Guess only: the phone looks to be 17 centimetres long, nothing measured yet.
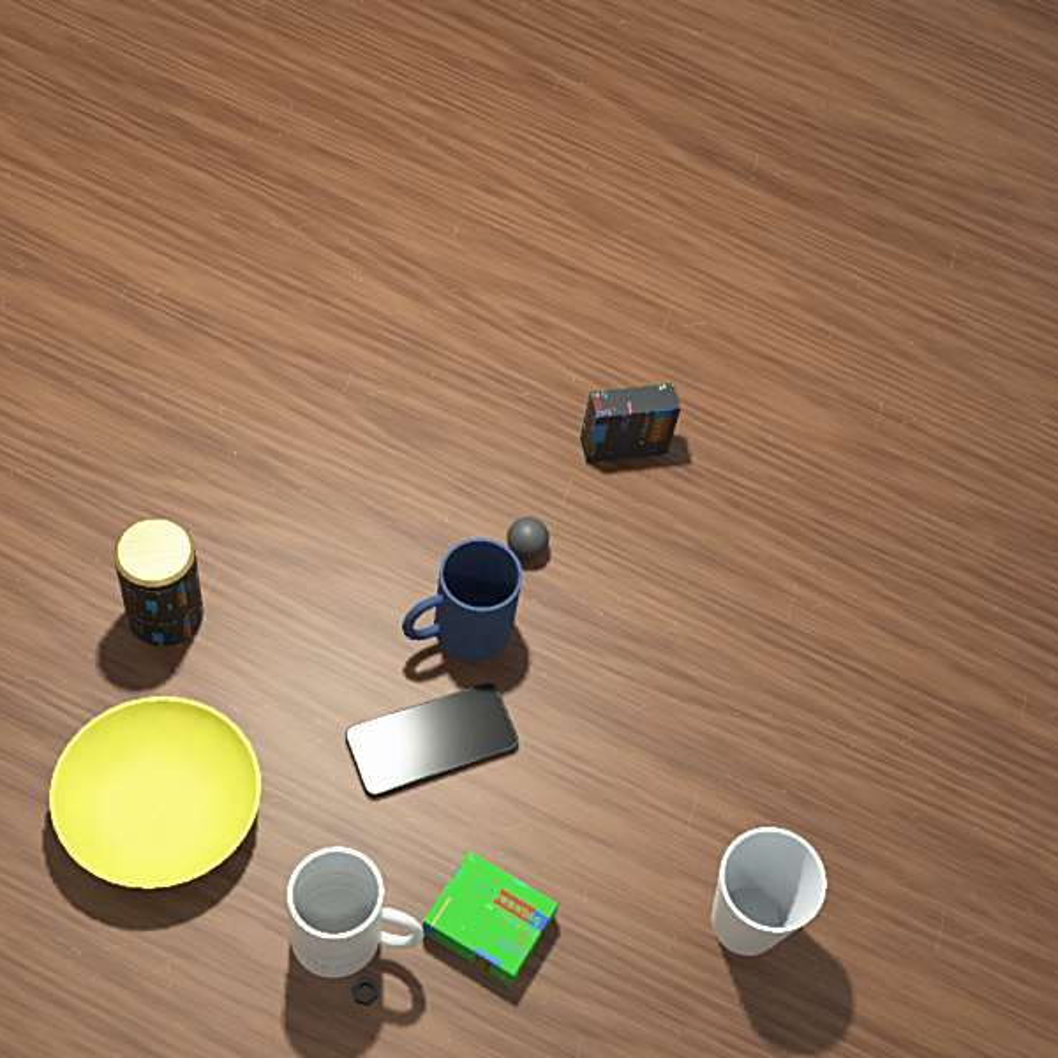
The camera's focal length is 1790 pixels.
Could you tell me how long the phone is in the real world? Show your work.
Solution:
Distance: about 157.7 cm
Endpoints: (356, 764), (506, 714)
Apparent size = sqrt((506 - 356)^2 + (764 - 714)^2) = 158 px
Physical size = distance * apparent size / focal length = 157.7 * 158 / 1790 = 13.9 cm
